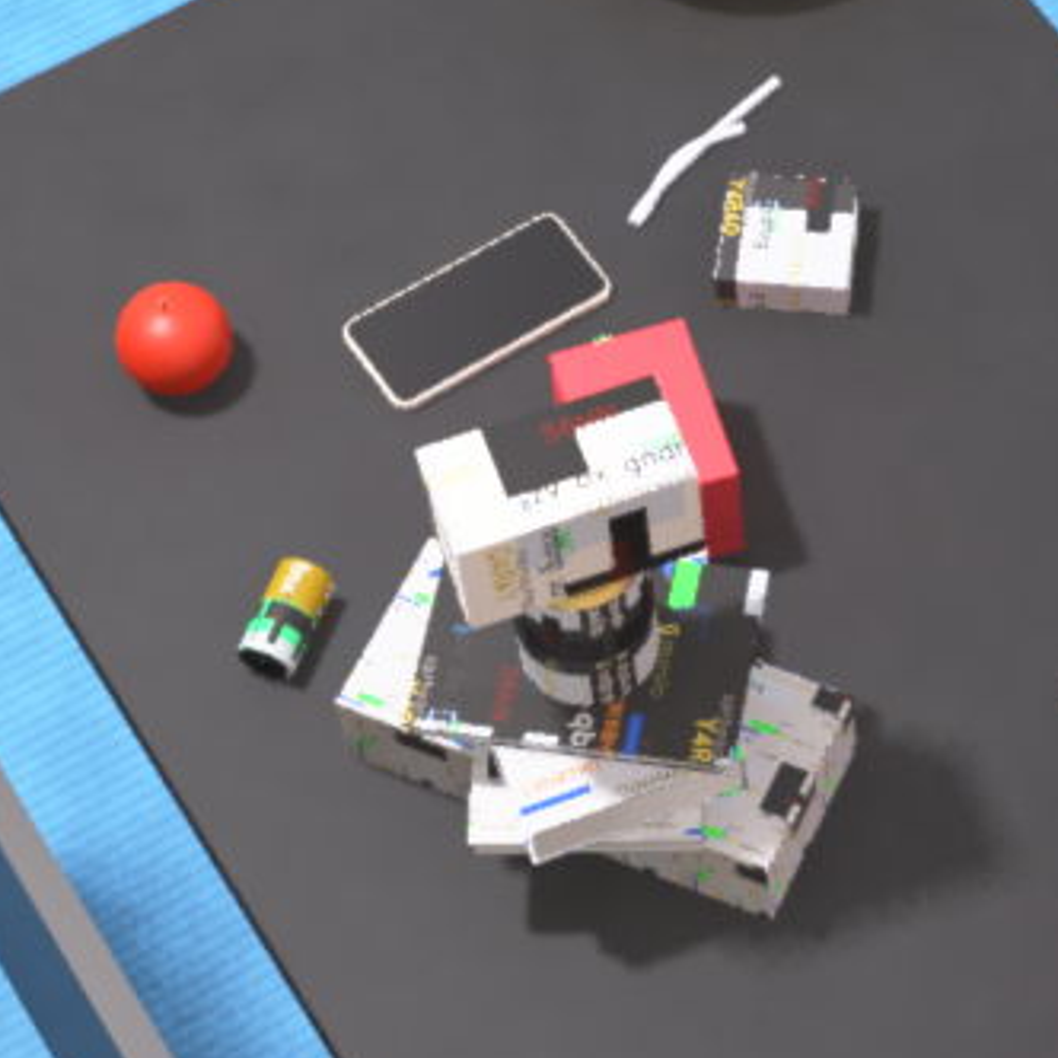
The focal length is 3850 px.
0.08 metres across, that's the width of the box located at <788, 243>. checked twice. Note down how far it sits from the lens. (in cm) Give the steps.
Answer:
Real span ≈ 8.0 cm (your figure)
Opposite edges: (721, 238), (851, 248)
Apparent span = √((851 - 721)² + (248 - 238)²) = 130 px
Distance from the camera = focal length × real span / apparent span = 3850 × 8.0 / 130 = 236.9 cm
